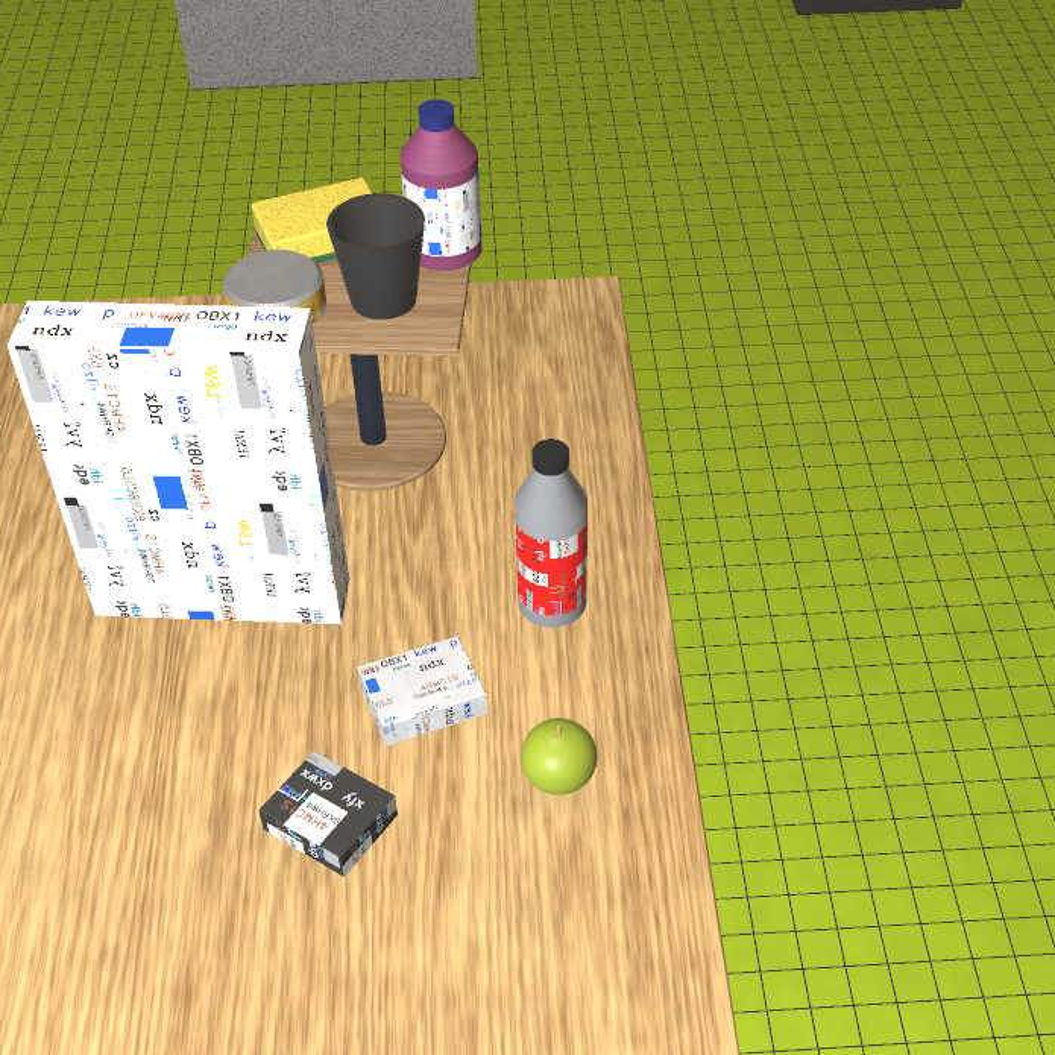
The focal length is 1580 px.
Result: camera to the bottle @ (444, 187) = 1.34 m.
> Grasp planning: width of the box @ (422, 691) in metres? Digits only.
0.09
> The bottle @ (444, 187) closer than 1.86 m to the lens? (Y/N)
Y
